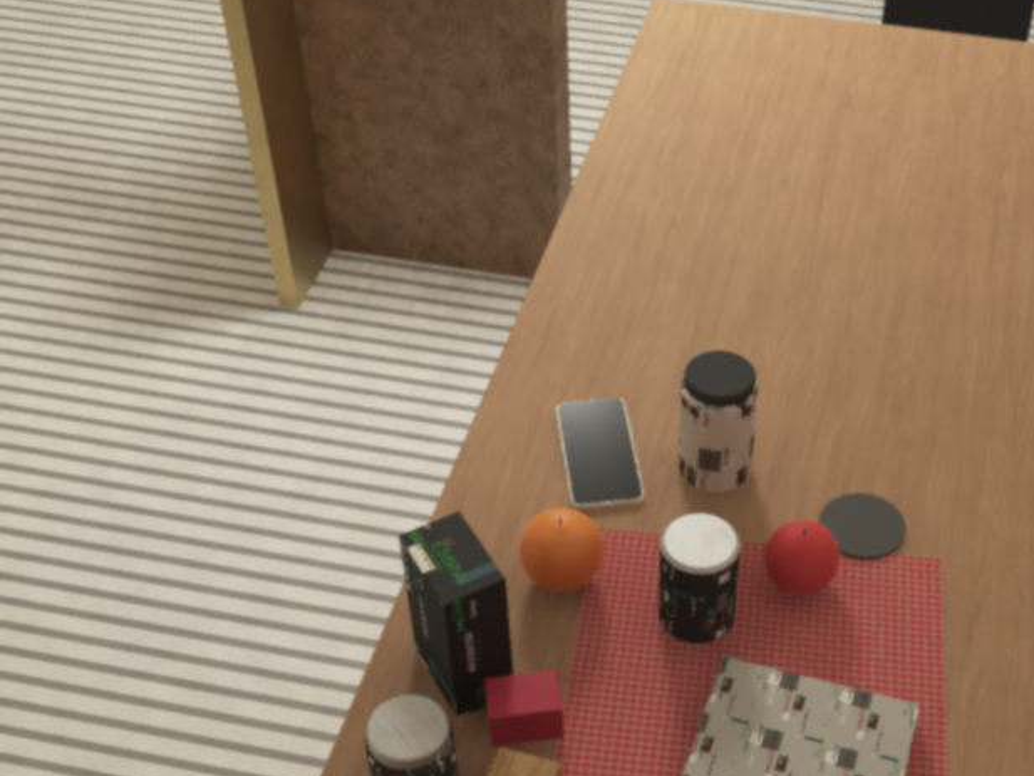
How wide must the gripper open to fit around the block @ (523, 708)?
Around 6 centimeters, I'd say.
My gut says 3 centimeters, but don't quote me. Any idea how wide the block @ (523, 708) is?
6 centimeters or so.
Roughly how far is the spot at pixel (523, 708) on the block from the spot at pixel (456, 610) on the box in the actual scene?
That's roughly 12 centimeters.
